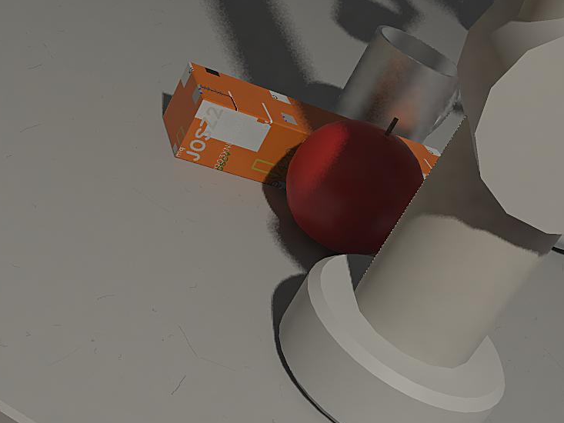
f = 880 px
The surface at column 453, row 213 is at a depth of 13.1 inches.
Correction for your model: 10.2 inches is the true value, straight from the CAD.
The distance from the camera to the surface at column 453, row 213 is 10.2 inches.
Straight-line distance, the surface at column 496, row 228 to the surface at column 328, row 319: 2.3 inches.
